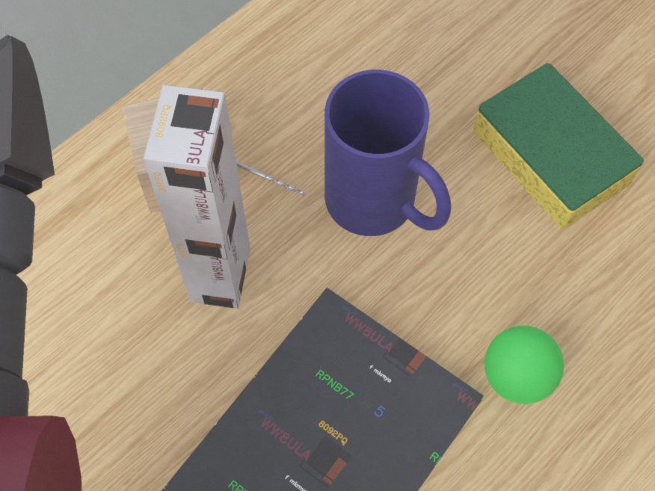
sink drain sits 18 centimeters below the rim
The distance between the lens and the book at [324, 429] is 65.2 centimeters.
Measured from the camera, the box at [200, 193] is 54.5 centimeters away.
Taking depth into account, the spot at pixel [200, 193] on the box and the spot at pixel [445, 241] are 24.2 centimeters apart.
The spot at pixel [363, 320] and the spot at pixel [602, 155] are 21.4 centimeters apart.
